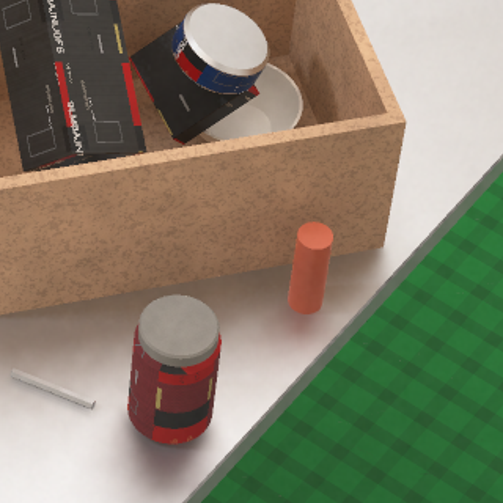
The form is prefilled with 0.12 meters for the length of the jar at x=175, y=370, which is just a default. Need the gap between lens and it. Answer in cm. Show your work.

Real span ≈ 13.2 cm
Opposite edges: (167, 443), (181, 296)
Span in the image = sqrt((181 - 167)^2 + (443 - 296)^2) = 148 px
Focal length ≈ 2990 px
Distance from the camera = focal length * real span / span in the image = 2990 * 13.2 / 148 = 266.7 cm
